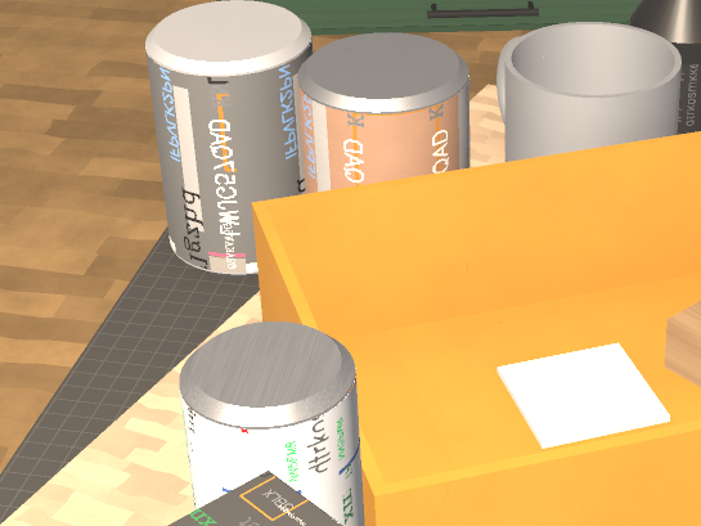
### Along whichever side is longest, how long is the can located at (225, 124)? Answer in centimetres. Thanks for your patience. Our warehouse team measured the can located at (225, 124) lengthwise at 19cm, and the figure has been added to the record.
19 centimetres.

